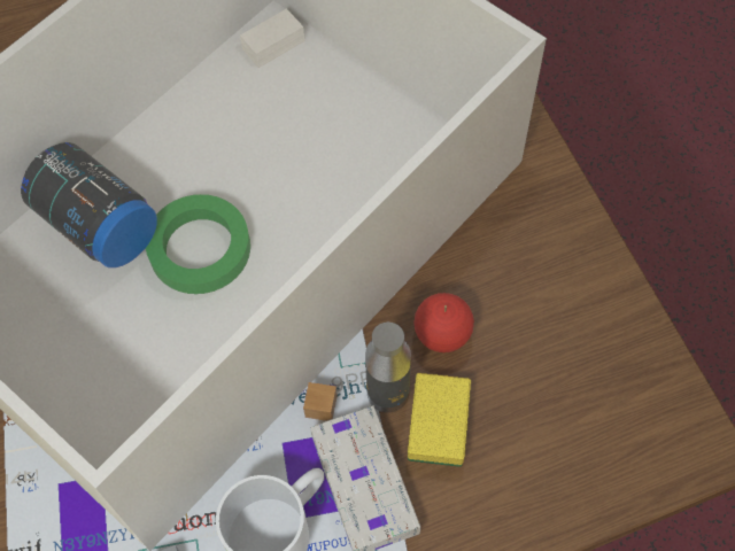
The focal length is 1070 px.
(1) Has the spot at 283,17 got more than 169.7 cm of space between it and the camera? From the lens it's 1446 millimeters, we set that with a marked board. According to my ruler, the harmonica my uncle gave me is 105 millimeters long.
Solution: No
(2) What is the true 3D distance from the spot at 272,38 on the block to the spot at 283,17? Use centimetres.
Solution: 3.8 cm
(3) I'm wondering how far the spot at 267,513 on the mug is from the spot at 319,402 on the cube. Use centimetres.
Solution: 13.4 cm
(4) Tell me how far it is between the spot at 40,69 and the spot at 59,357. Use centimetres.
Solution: 33.3 cm
